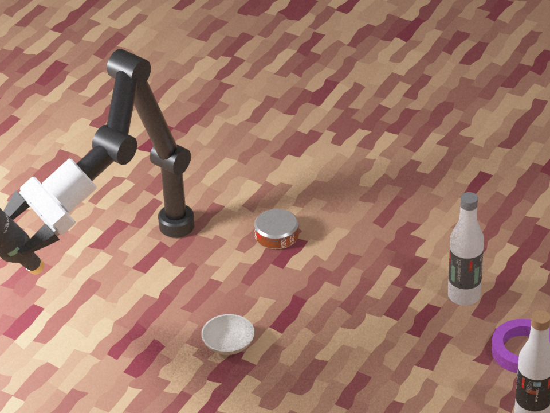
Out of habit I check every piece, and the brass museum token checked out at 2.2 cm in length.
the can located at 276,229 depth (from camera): 329 cm
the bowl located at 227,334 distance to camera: 312 cm
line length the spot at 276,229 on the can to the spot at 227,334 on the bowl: 26 cm
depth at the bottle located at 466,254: 309 cm
